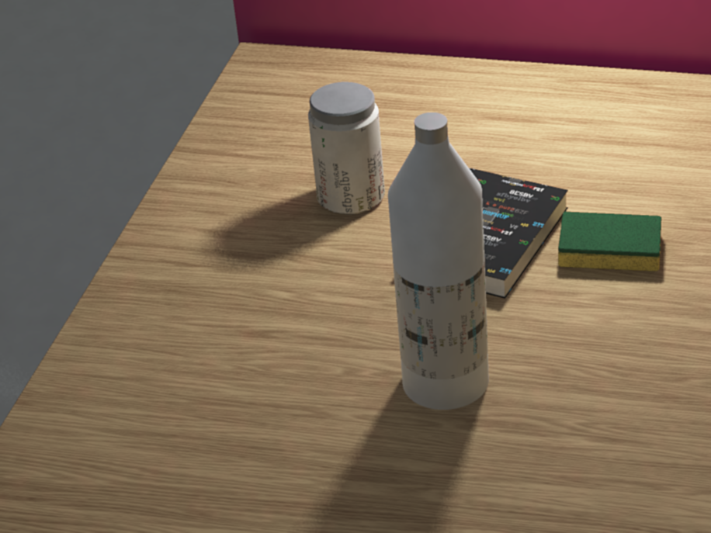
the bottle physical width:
0.09 m.
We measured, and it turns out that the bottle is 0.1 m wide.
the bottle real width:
0.1 m.
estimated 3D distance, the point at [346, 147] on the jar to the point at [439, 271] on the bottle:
0.42 m.
